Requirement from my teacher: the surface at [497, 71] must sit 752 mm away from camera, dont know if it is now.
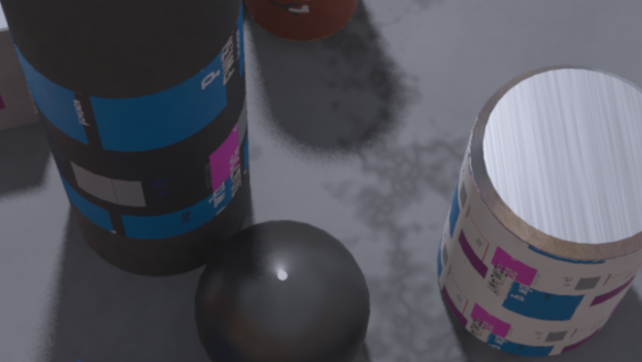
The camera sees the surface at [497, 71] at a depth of 573 mm.
